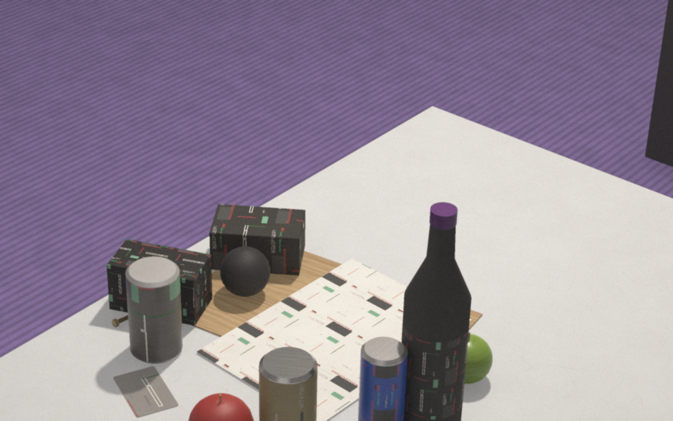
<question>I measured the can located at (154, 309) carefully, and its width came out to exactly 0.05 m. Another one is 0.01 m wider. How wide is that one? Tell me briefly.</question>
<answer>That comes to 0.06 m.</answer>
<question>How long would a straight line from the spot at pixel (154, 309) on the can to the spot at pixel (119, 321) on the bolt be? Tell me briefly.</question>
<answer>Straight line: 0.1 m.</answer>
